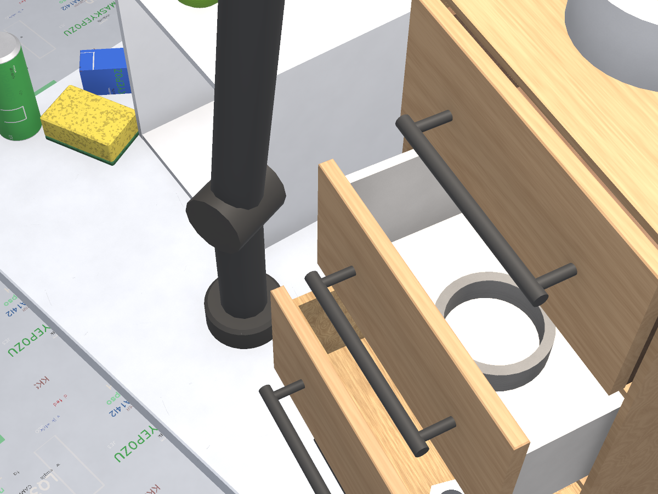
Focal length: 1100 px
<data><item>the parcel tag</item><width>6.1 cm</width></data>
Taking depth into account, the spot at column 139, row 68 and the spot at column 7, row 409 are 83.9 cm apart.
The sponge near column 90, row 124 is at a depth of 129.5 cm.
